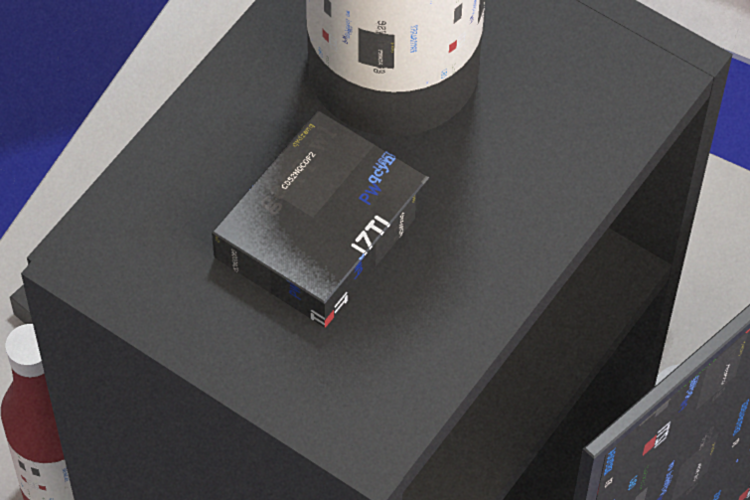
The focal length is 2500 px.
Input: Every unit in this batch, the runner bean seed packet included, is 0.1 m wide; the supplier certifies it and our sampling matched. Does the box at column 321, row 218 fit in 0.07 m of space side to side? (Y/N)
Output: N.
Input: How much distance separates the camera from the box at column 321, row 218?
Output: Roughly 1.21 m.
